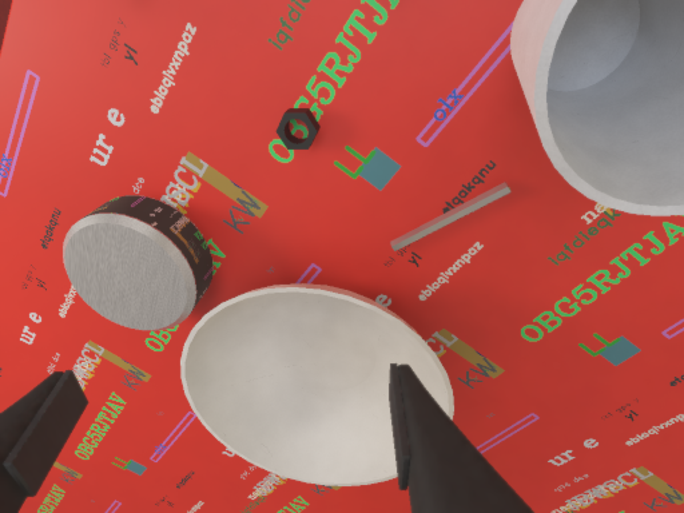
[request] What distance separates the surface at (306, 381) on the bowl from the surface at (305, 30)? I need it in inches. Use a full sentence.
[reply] The 3D distance between the surface at (306, 381) on the bowl and the surface at (305, 30) comes to 9.3 in.
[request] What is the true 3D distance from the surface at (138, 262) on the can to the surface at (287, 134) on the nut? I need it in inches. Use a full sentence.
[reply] The segment joining the surface at (138, 262) on the can and the surface at (287, 134) on the nut has a length of 4.6 in.
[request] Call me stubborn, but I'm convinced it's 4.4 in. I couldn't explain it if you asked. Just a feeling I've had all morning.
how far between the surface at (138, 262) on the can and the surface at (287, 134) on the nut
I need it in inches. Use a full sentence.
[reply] Between the surface at (138, 262) on the can and the surface at (287, 134) on the nut, the distance is 4.6 in.
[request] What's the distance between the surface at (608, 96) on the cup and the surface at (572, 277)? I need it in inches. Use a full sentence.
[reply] The distance from the surface at (608, 96) on the cup to the surface at (572, 277) is 4.3 in.
